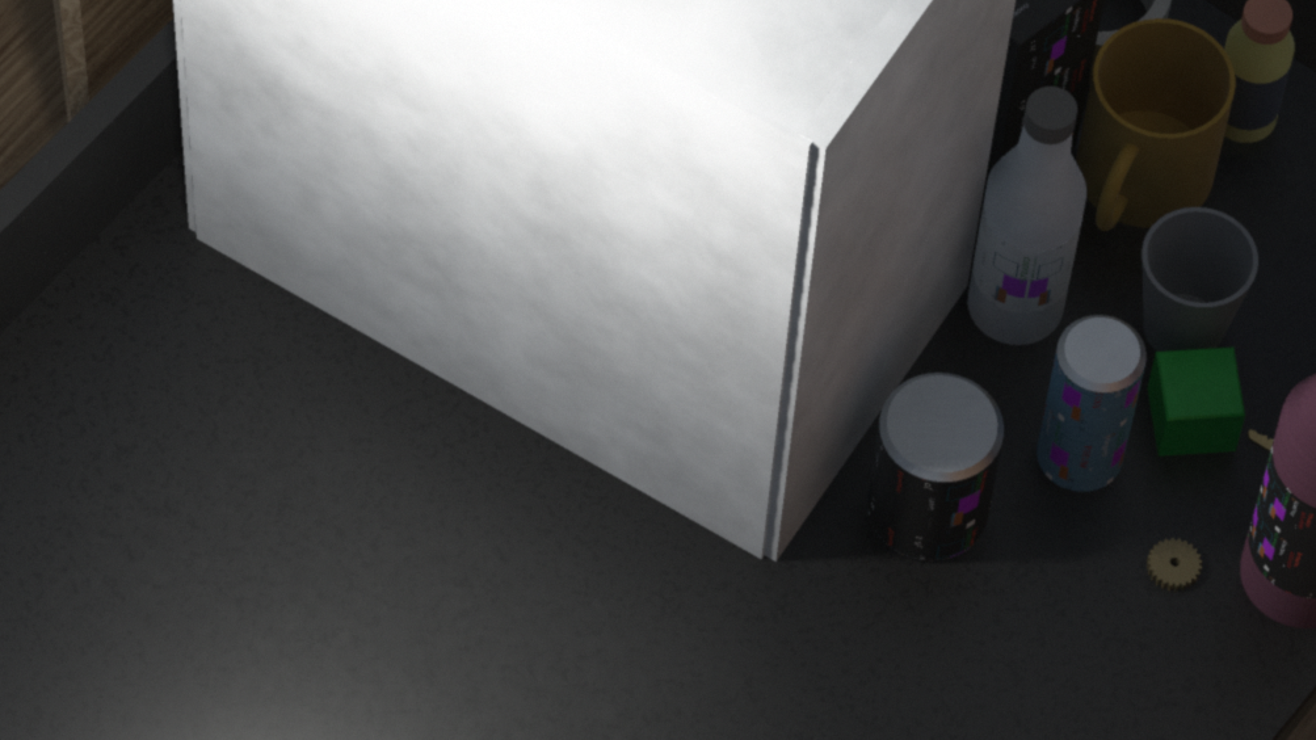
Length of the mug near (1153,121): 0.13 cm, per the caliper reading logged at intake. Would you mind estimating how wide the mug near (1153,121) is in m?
Approx. 0.09 m.
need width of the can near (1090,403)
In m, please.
Approx. 0.05 m.
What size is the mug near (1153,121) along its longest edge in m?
About 0.13 m, going by the photo. Is 0.13 cm a typo?
